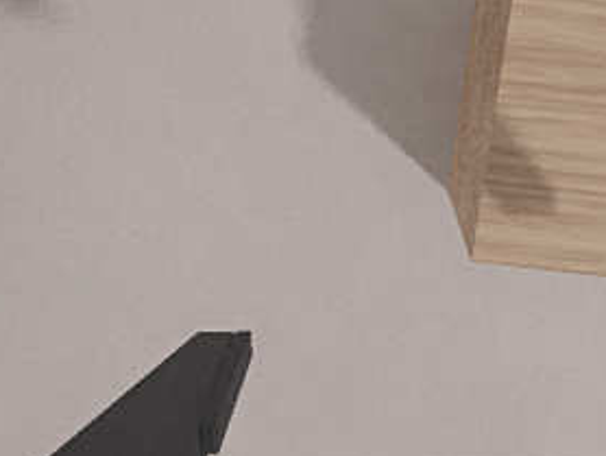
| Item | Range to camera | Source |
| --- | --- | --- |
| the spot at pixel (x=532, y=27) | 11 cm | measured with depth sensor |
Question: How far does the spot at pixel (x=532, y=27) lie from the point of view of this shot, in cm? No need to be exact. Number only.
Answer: 11

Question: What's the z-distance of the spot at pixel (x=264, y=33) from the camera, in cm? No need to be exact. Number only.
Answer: 16

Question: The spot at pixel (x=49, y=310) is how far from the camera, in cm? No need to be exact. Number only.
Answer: 19

